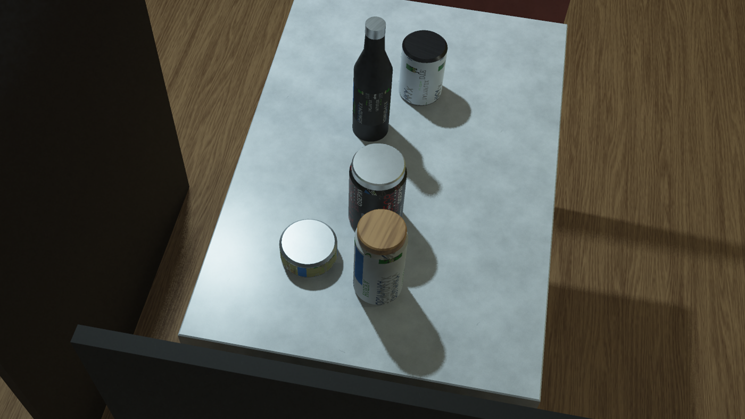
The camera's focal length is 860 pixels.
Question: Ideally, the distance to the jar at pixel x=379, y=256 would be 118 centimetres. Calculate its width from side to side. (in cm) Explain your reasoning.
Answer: Depth ≈ 114.5 cm
Opposite edges: (353, 255), (405, 257)
Size in pixels = √((405 - 353)² + (257 - 255)²) = 52 px
Actual size = depth × size in pixels / focal length = 114.5 × 52 / 860 = 6.9 cm
